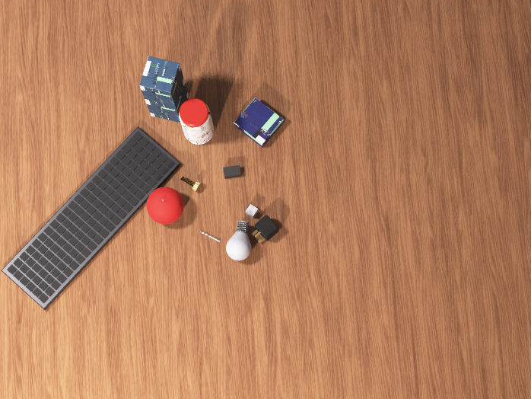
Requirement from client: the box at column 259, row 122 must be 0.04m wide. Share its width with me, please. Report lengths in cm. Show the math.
Distance: about 328.9 cm
Endpoints: (244, 111), (273, 133)
Apparent span = sqrt((273 - 244)^2 + (133 - 111)^2) = 36 px
Focal length: about 1490 px
Physical span = distance * apparent span / focal length = 328.9 * 36 / 1490 = 7.9 cm
